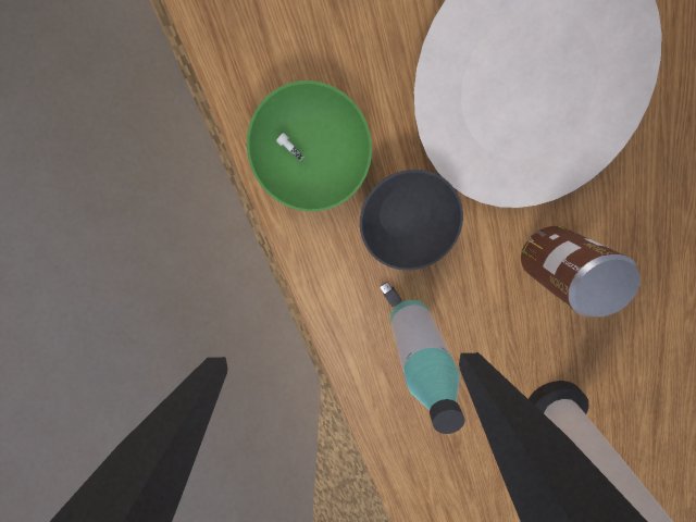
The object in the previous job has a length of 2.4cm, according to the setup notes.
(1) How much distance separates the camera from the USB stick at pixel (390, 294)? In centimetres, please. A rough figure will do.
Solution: 46cm.
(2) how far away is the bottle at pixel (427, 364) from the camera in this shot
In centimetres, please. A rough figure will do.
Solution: 36cm.
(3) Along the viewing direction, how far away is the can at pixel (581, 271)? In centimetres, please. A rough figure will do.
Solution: 35cm.
